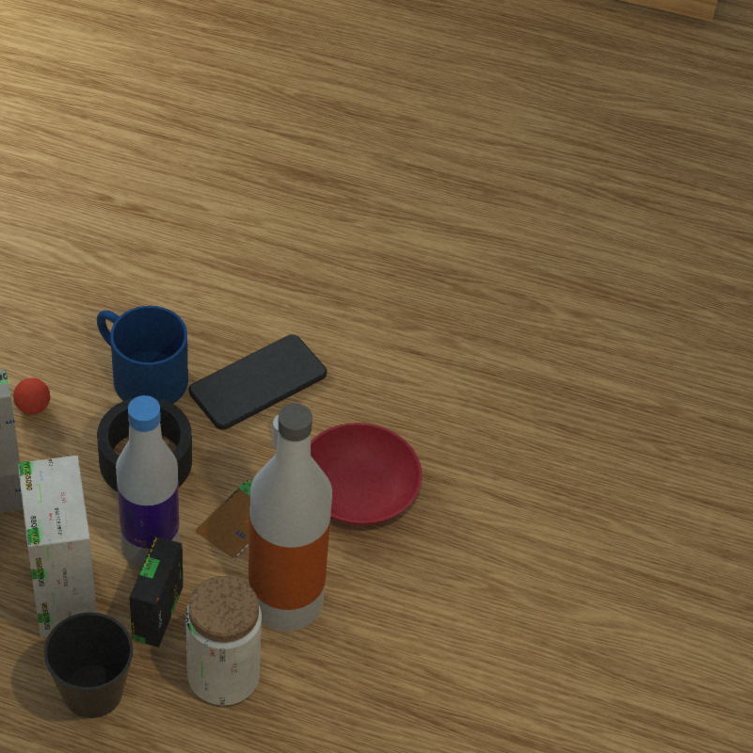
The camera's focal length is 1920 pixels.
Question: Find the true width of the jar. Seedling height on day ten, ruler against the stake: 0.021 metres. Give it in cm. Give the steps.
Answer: Depth ≈ 177.8 cm
Endpoints: (186, 640), (260, 640)
Size in the image = 260 - 186 = 74 px
Physical size = depth * size in the image / focal length = 177.8 * 74 / 1920 = 6.9 cm
